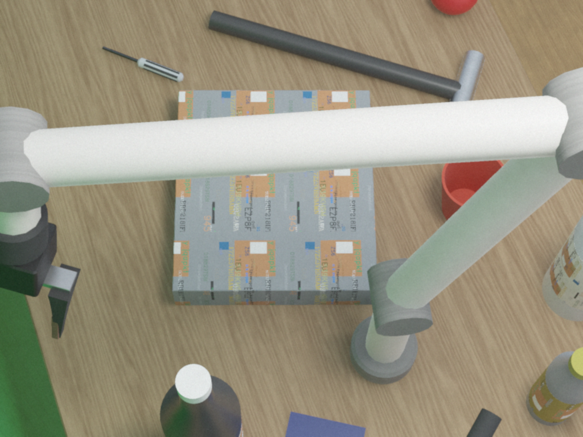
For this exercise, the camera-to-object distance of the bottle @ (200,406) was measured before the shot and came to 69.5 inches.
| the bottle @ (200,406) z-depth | 69.5 inches. |
